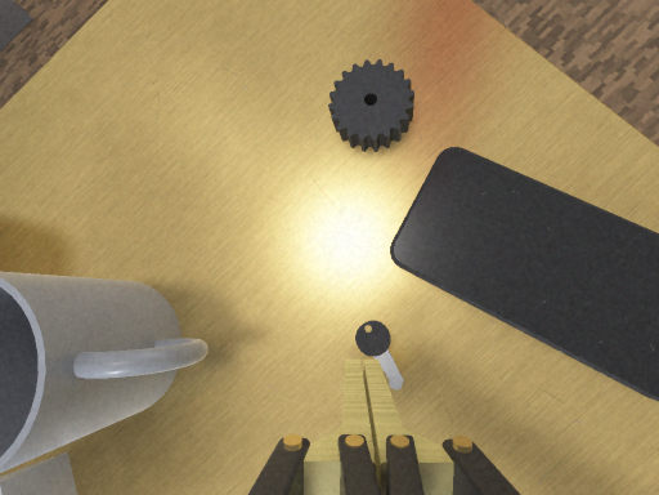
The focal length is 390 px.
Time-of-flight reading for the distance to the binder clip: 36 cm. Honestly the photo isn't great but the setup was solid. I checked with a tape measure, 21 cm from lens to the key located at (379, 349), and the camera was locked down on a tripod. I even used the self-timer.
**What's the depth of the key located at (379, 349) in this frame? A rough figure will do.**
21 cm.

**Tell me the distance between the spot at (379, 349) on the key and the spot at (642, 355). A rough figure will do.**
Approx. 12 cm.

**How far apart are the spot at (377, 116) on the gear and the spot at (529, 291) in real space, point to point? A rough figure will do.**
Approx. 12 cm.

